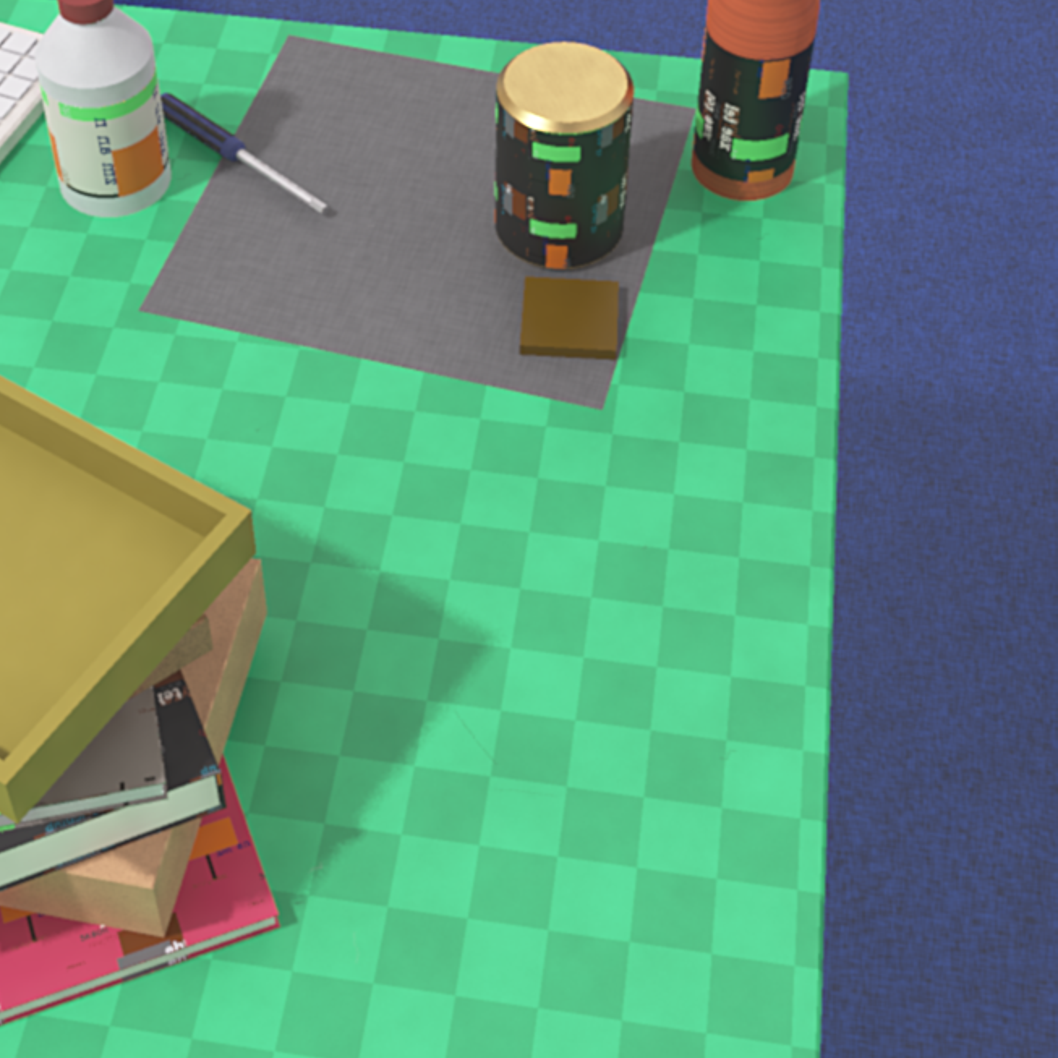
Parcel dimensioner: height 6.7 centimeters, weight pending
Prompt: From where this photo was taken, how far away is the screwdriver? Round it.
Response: Around 120 centimeters.

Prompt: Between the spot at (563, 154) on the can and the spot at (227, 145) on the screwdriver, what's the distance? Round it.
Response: Around 23 centimeters.

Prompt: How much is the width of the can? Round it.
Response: Around 7 centimeters.

